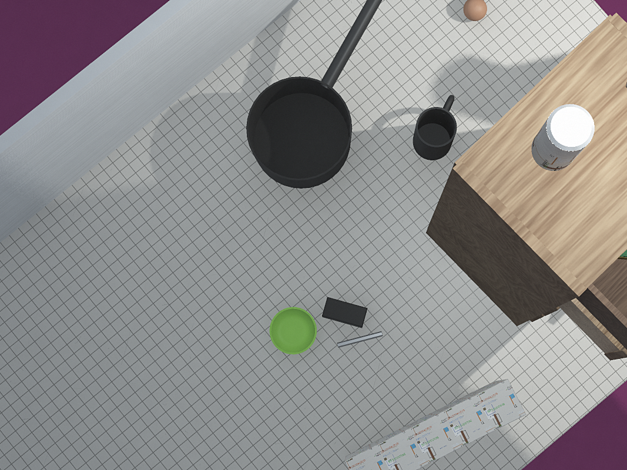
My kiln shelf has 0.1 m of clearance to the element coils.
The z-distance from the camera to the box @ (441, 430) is 1.9 m.
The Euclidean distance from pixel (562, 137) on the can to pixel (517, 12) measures 0.8 m.
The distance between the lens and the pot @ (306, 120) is 2.2 m.
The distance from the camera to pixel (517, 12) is 2.2 m.
